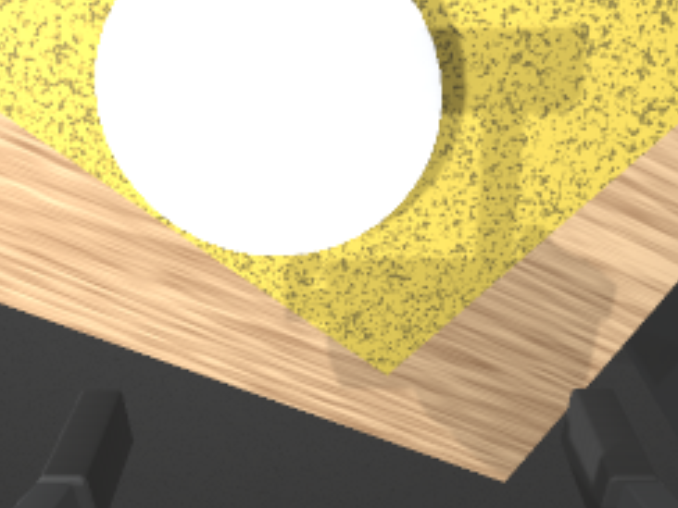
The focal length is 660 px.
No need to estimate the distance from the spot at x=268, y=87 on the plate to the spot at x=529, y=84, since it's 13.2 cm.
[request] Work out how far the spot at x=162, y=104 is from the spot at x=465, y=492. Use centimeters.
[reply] 140.5 cm
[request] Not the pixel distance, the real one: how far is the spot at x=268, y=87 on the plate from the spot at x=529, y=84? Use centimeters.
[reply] 13.2 cm
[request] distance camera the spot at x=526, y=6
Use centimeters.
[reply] 31.2 cm
